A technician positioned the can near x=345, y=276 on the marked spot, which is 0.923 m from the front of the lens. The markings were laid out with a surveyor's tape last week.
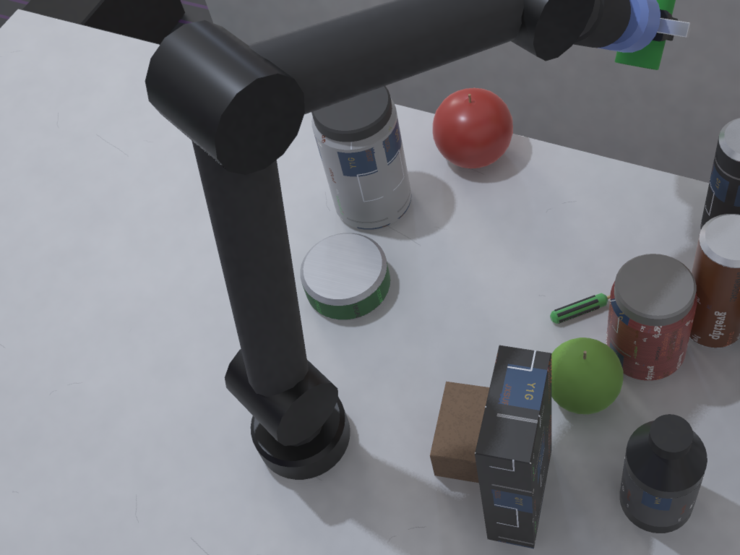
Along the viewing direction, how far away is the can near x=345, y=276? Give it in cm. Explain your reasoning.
Depth = 92.3 cm (from the question)
Answer: 92.3 cm
